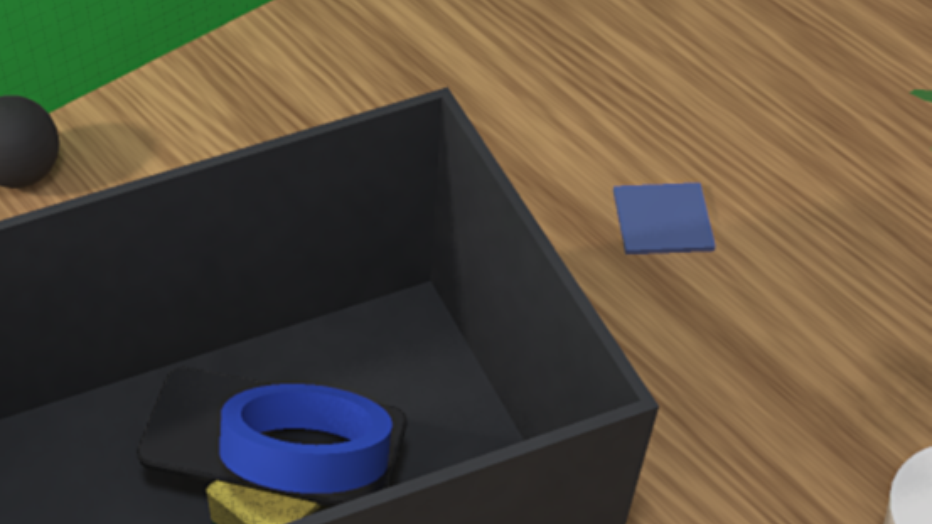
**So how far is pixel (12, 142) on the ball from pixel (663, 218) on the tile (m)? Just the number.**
0.464

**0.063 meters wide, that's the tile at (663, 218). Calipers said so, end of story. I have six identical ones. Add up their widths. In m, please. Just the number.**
0.378

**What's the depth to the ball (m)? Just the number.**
1.05

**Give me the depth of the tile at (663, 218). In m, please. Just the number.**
1.053

